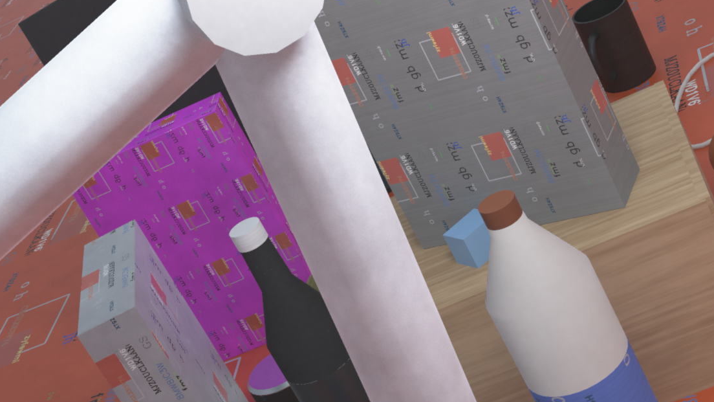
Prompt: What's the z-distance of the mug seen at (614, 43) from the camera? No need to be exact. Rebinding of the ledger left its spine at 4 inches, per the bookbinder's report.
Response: Roughly 76 inches

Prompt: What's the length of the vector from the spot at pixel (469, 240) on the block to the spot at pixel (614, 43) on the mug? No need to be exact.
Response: Roughly 26 inches

